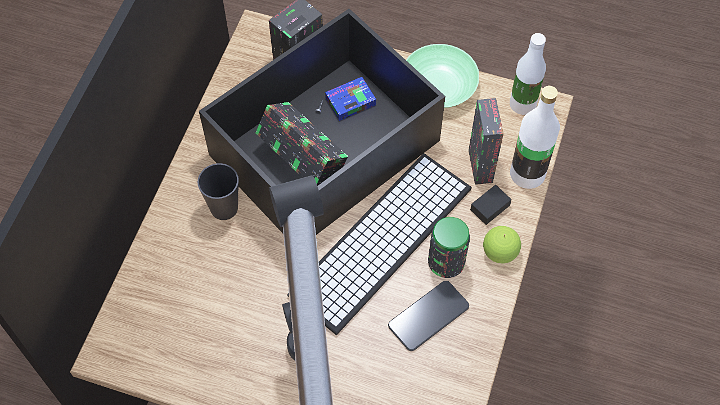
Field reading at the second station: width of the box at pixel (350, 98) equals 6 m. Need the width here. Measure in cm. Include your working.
6 m can't be right, so I'll go by the picture.
Depth ≈ 234.8 cm
Endpoints: (330, 107), (370, 90)
Span in pixels = √((370 - 330)² + (107 - 90)²) = 43 px
Focal length ≈ 1070 px
Actual span = depth · span in pixels / focal length = 234.8 · 43 / 1070 = 9.4 cm
